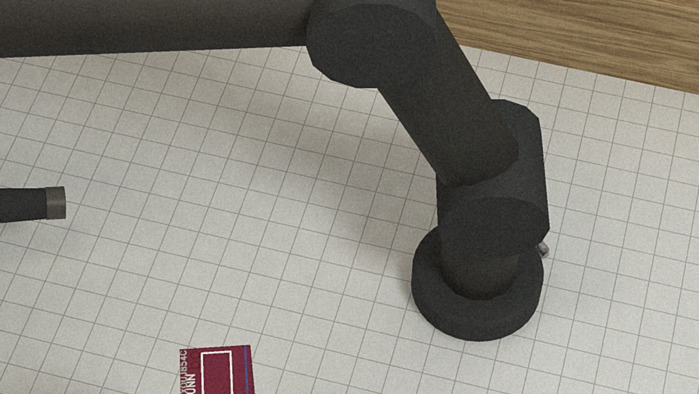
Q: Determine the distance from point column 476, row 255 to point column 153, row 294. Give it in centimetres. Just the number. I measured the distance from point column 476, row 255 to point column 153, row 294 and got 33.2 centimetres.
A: 33.2
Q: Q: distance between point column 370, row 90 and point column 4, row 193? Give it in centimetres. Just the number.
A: 42.2
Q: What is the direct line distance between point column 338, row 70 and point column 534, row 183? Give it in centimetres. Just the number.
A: 24
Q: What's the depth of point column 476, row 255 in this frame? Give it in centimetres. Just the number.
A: 133.9
